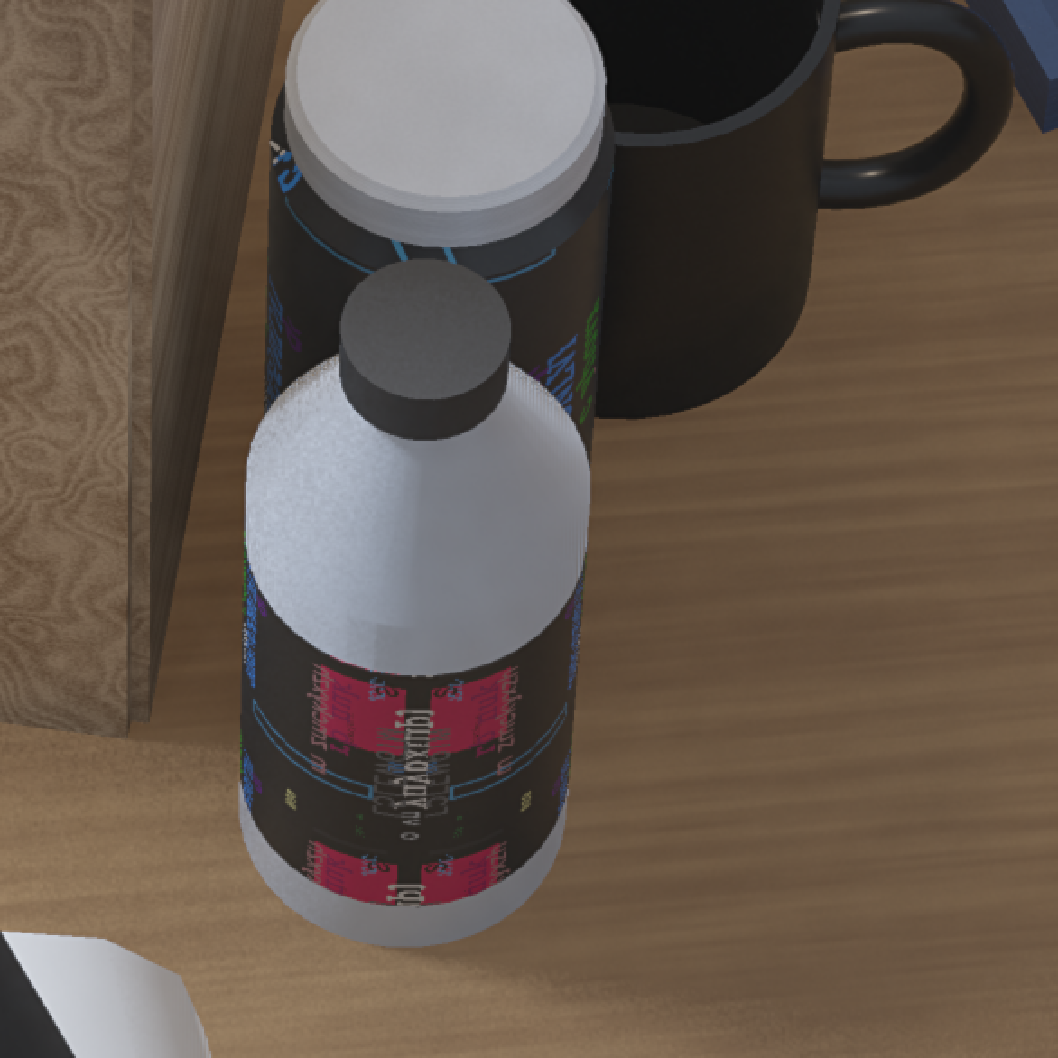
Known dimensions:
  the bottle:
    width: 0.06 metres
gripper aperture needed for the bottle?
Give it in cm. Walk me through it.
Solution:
Actual size = 6.0 cm, as given
No estimate is needed, so the answer is 6.0 cm.
